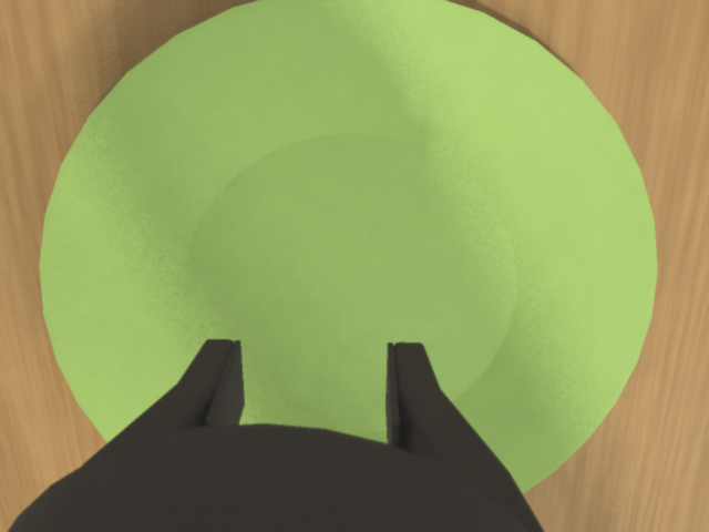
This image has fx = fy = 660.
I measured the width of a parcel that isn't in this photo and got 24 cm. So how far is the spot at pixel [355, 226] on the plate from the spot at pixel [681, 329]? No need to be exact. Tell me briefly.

They're about 16 cm apart.

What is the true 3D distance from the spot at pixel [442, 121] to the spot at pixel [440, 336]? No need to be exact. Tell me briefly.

approx 10 cm

